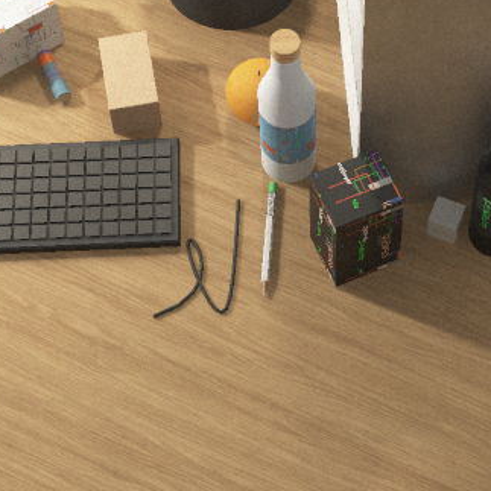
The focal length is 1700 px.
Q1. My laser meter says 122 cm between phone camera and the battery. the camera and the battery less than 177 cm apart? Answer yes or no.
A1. Yes

